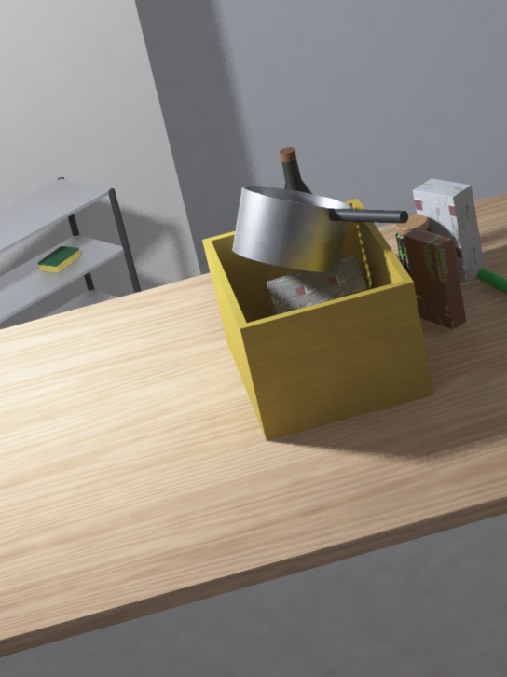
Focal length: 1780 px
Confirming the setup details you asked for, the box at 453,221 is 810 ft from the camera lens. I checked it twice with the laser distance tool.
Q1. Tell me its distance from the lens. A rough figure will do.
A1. I think there's been a mix-up: it looks like 11 ft, not 810 ft.

